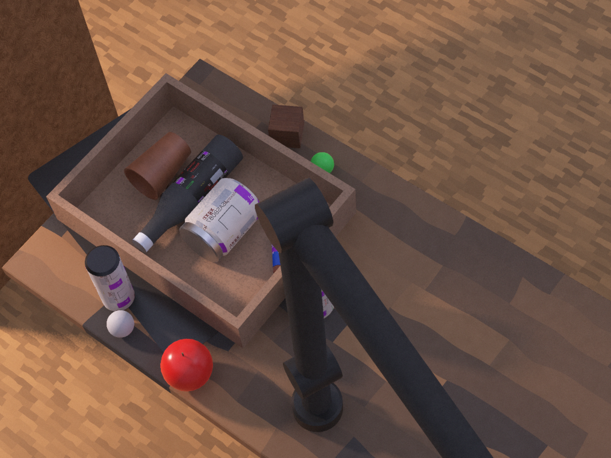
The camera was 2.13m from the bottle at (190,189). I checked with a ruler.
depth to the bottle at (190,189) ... 2.13m
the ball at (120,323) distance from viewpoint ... 2.03m
